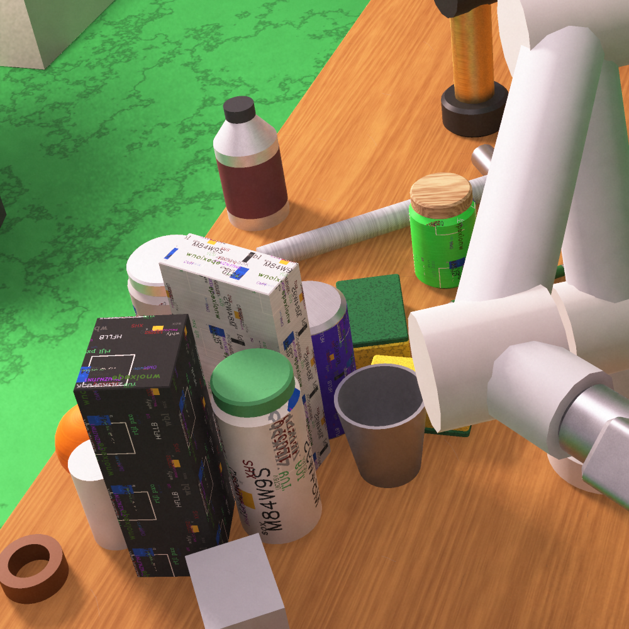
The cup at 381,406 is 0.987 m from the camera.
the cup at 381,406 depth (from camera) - 0.987 m
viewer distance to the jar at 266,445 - 0.867 m
